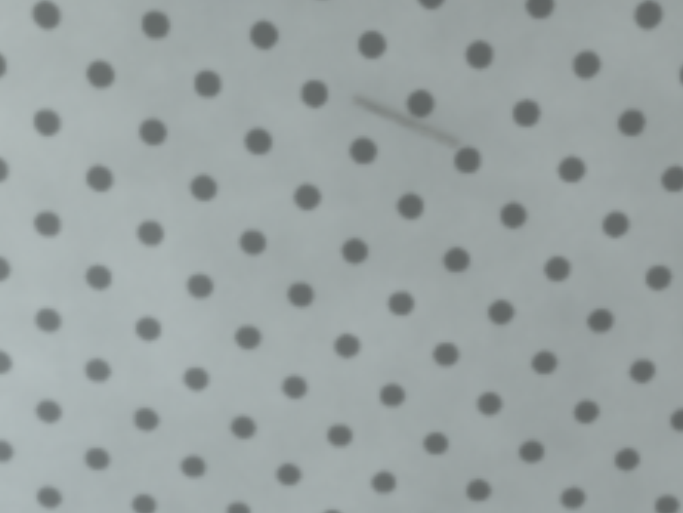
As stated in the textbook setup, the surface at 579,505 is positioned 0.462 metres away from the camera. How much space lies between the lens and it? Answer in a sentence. Measured from the camera, the surface at 579,505 is 0.462 metres away.
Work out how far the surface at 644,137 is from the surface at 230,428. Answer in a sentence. The distance from the surface at 644,137 to the surface at 230,428 is 0.268 metres.
